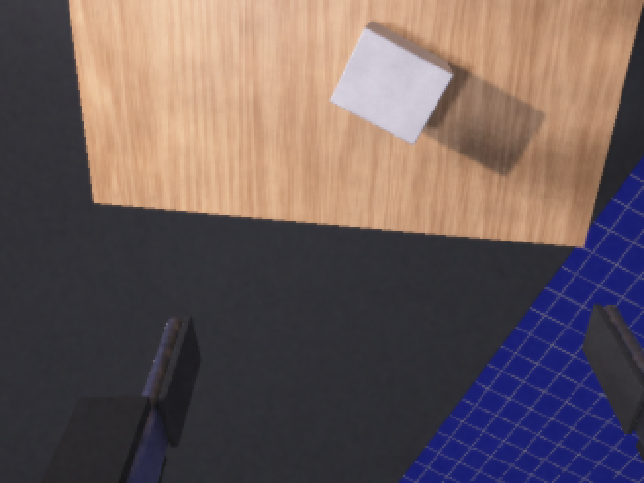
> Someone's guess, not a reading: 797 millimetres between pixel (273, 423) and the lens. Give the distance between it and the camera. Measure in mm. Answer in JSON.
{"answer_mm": 621}
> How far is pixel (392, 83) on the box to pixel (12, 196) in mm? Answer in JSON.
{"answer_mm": 372}
